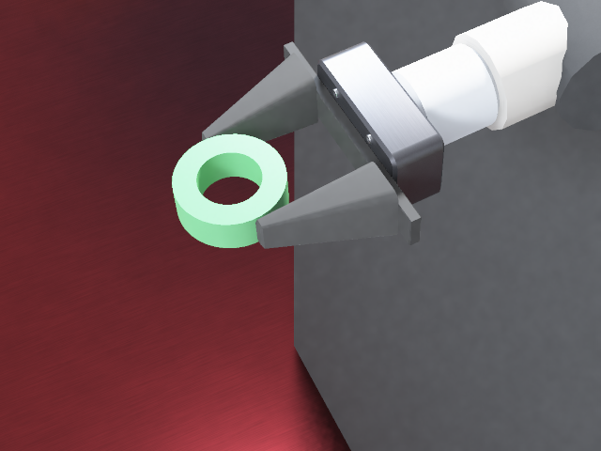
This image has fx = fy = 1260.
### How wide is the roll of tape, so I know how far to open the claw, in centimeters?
~5.4 cm.

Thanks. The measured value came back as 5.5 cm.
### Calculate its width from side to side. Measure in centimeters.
5.5 cm.

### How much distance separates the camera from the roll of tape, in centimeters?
~63.4 cm.

